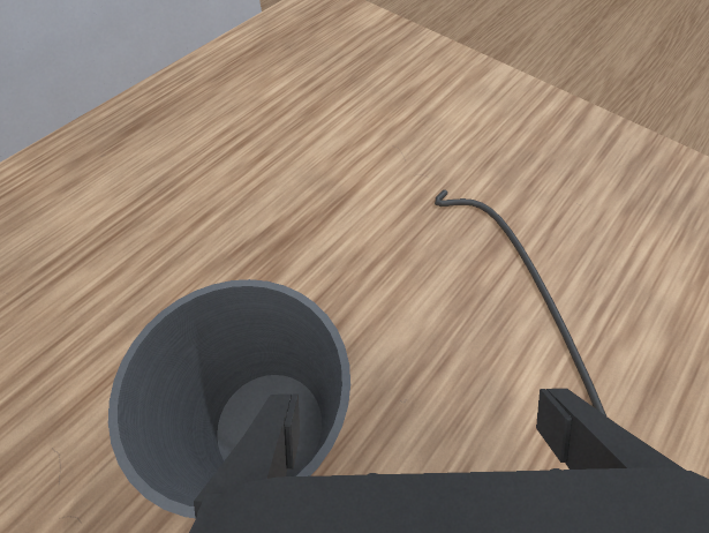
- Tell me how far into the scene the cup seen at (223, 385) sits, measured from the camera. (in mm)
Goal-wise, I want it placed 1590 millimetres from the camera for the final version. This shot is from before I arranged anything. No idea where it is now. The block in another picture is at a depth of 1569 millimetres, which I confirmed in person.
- About 214 millimeters.
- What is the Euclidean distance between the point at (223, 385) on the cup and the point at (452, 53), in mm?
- That's roughly 339 millimeters.
